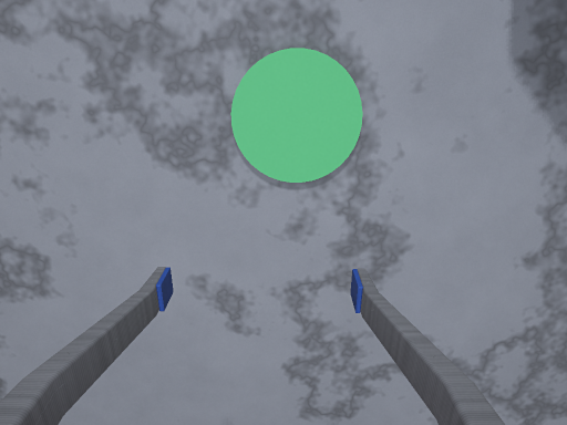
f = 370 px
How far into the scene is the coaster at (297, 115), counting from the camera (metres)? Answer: 0.257 metres
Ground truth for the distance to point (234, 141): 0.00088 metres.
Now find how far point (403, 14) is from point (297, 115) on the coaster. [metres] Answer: 0.091 metres
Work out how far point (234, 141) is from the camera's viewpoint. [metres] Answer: It looks closer to 0.267 metres, so I'd double-check that 0.00088 metres.
